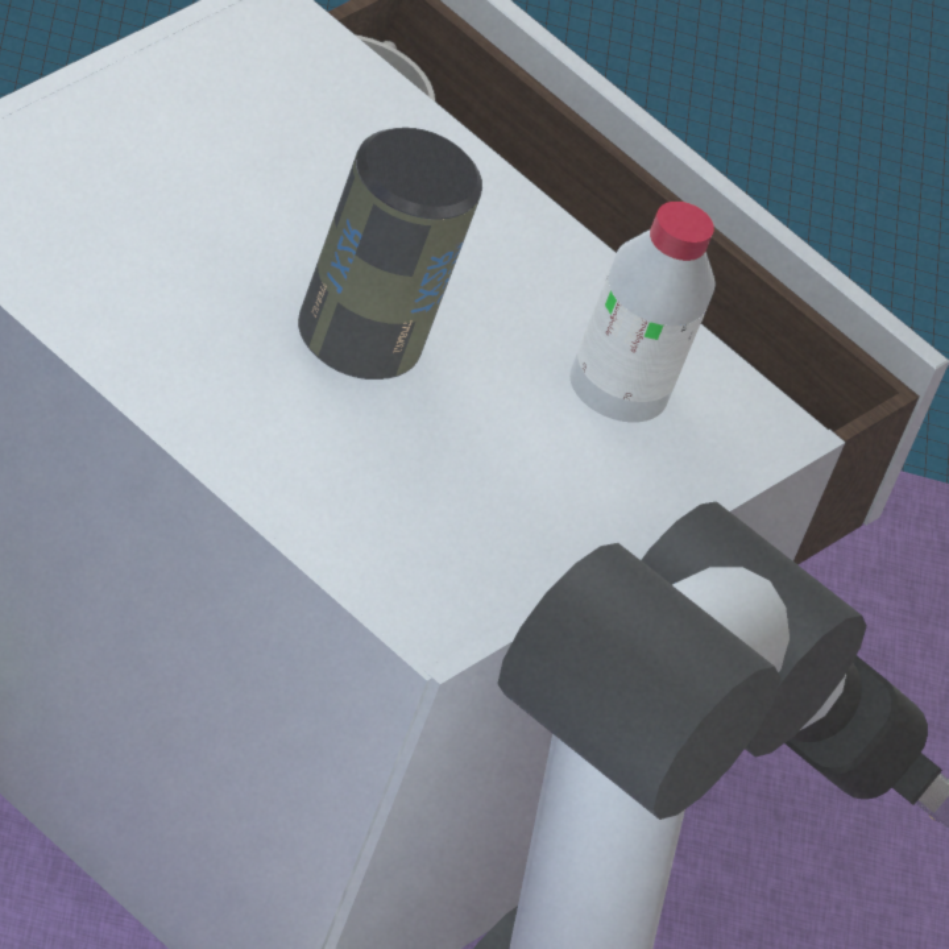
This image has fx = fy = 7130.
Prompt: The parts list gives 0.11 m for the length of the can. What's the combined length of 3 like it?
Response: That would be 0.33 m.

